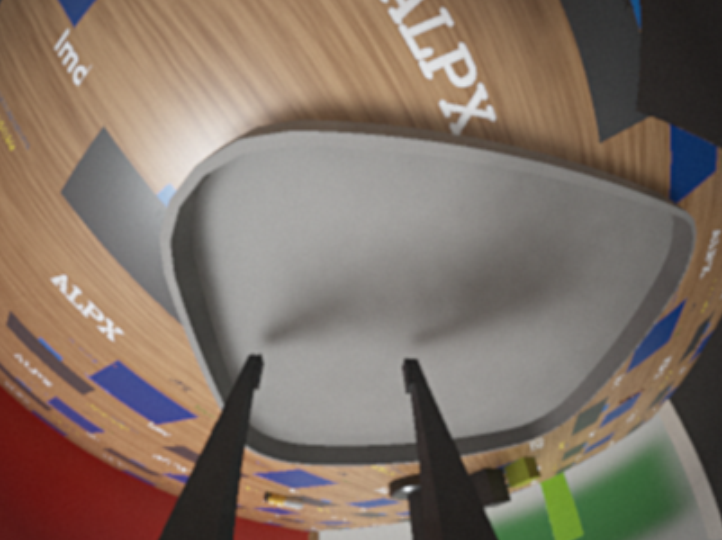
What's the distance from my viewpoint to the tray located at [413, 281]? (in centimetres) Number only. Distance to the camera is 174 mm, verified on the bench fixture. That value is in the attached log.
17.4
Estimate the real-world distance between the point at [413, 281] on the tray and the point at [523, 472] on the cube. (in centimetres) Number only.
55.4
